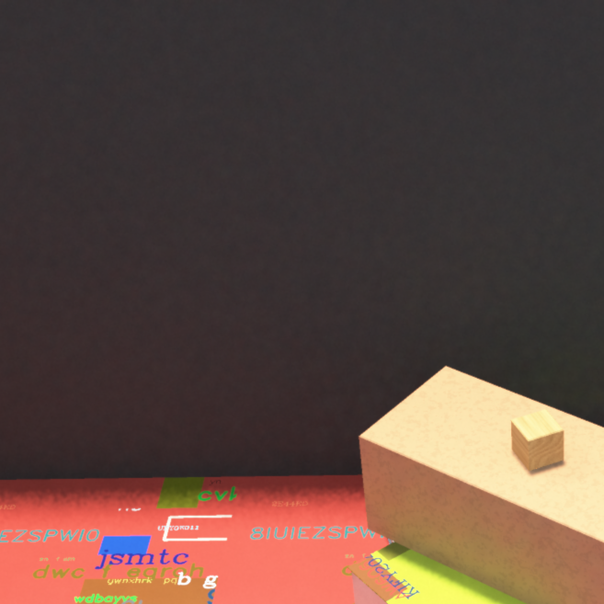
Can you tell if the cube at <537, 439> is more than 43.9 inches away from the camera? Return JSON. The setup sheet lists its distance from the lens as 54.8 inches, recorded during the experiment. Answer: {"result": true}
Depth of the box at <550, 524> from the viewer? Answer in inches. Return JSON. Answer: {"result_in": 53.5}
